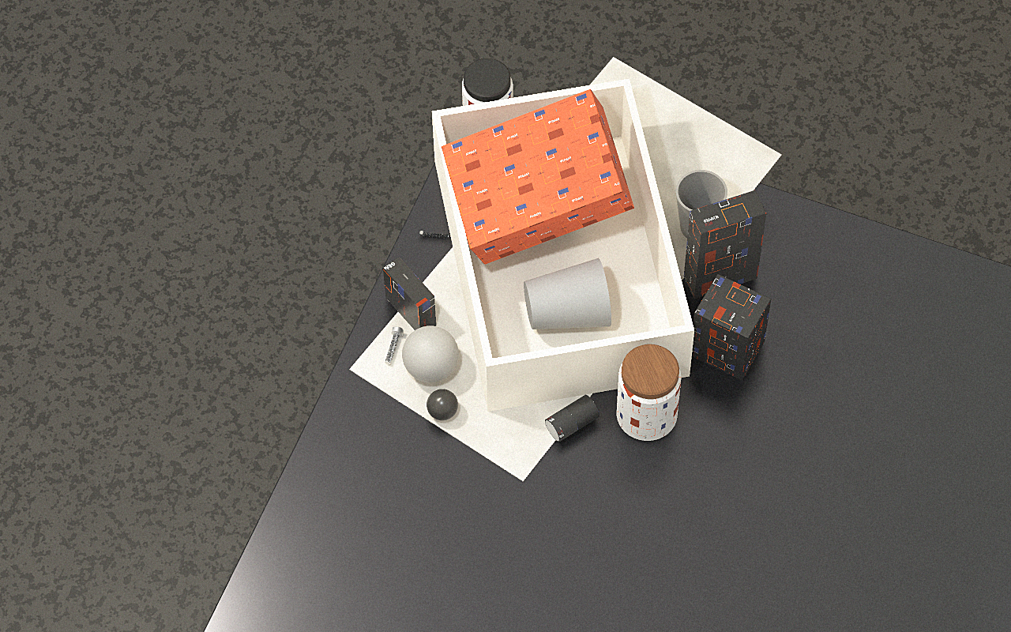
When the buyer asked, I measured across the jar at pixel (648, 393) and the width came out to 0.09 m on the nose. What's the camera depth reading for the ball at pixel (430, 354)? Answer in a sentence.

The camera is 4.06 m from the ball at pixel (430, 354).

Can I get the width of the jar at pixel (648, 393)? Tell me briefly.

0.09 m wide.

